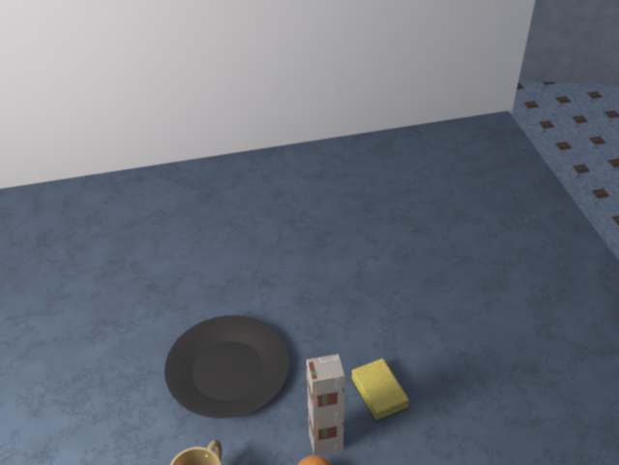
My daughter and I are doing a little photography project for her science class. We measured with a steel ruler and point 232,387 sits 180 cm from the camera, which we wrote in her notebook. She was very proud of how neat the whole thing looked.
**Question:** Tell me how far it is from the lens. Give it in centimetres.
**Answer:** 180 cm

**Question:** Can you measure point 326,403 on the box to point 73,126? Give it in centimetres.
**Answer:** 126 cm

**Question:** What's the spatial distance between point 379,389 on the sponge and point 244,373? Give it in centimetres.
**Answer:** 34 cm

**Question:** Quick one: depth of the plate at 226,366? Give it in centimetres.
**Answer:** 184 cm

